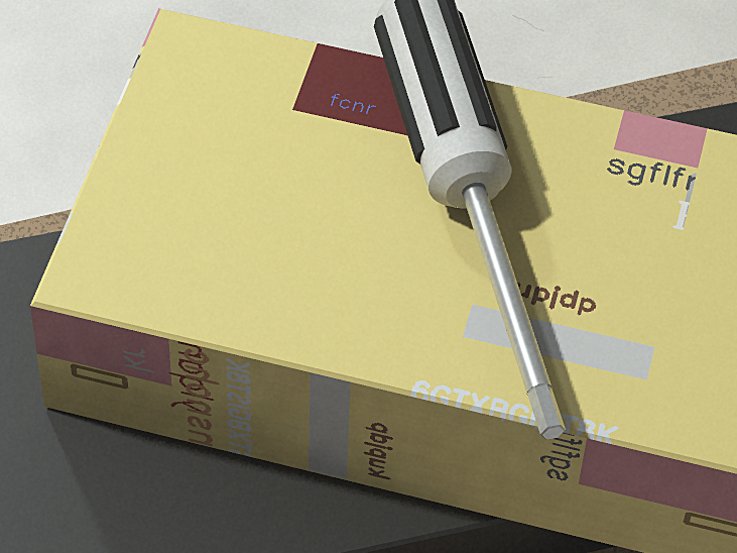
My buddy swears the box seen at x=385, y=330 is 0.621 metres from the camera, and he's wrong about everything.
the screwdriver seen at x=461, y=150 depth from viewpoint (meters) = 0.508
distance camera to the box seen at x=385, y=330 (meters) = 0.503
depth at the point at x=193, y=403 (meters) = 0.518
